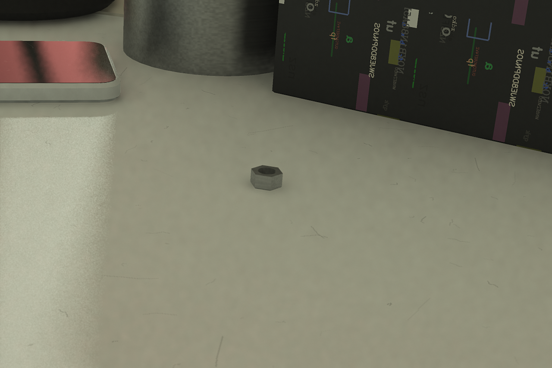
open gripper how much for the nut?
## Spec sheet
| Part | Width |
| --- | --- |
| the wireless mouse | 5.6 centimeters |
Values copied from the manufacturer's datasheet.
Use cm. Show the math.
Distance from the camera ≈ 34.6 cm
Edge pixels: (250, 176), (282, 179)
Size in pixels = √((282 - 250)² + (179 - 176)²) = 32 px
Focal length ≈ 1020 px
Real size = distance from the camera · size in pixels / focal length = 34.6 · 32 / 1020 = 1.1 cm
